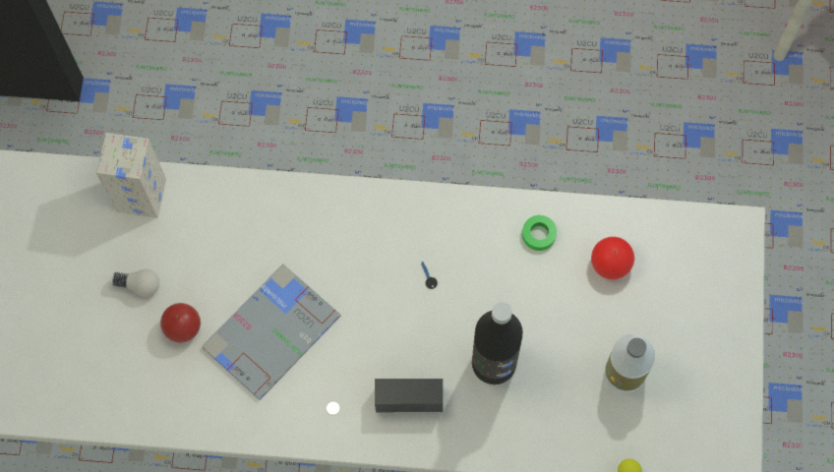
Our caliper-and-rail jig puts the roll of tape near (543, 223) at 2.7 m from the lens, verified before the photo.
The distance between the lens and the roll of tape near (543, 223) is 2.7 m.
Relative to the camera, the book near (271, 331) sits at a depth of 2.65 m.
